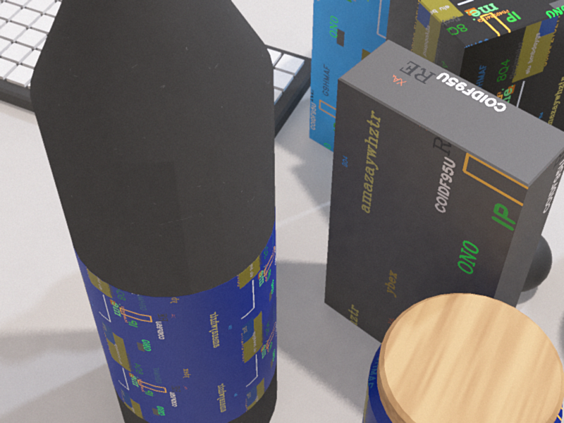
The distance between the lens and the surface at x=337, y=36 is 54.5 cm.
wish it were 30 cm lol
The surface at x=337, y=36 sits 54.5 cm from the camera.
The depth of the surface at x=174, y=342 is 37.9 cm.
